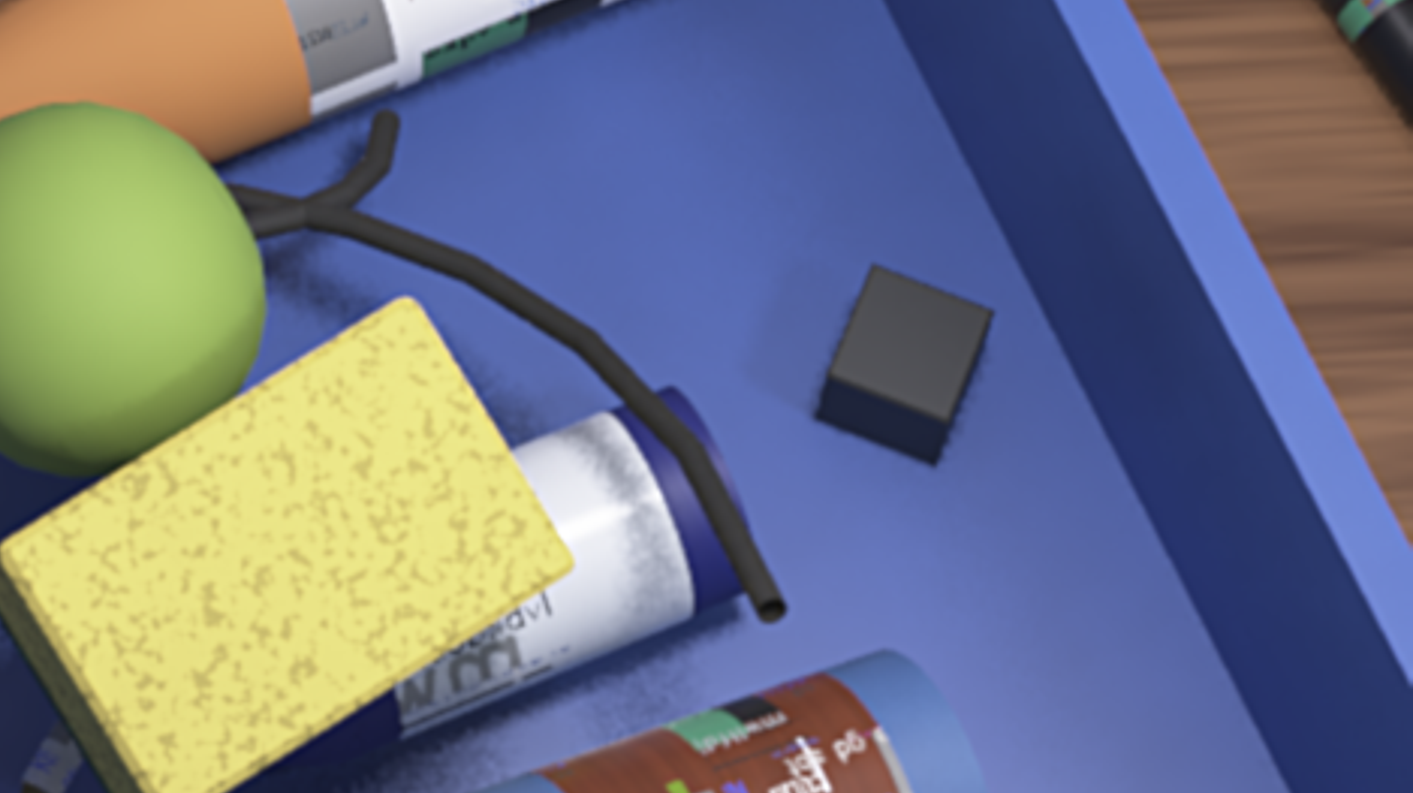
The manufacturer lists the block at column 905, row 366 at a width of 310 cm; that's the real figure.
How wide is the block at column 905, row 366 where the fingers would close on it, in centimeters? I think there's been a mix-up: it looks like 3 cm, not 310 cm.
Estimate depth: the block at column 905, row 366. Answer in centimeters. approximately 182 cm
